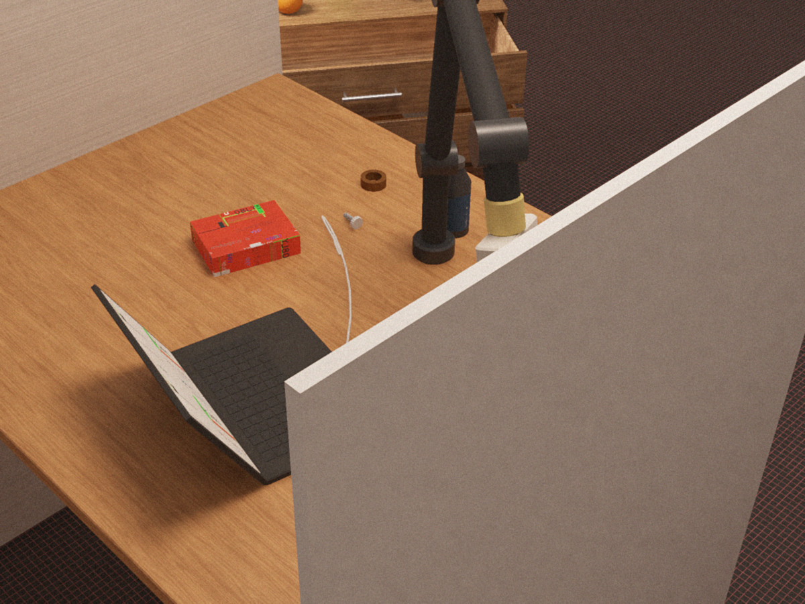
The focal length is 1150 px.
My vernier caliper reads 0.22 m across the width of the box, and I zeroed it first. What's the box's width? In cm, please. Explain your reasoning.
Physical size = 22.0 cm (from the question)
So the width is 22.0 cm.
